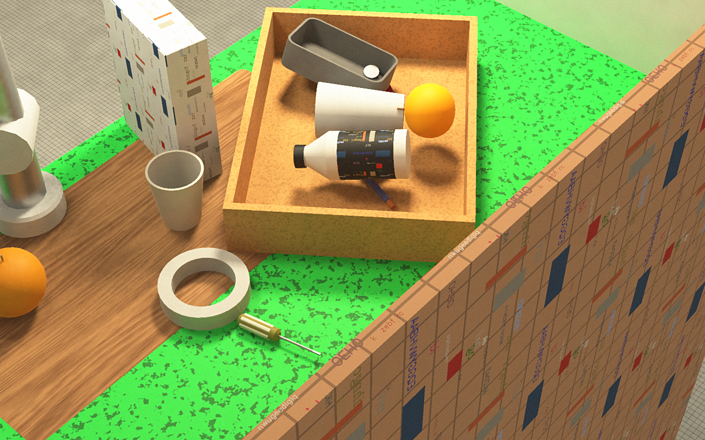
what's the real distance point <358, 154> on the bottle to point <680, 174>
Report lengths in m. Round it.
0.4m
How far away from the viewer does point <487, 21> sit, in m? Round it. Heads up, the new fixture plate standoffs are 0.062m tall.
1.8m
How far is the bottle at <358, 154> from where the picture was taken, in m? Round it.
1.5m
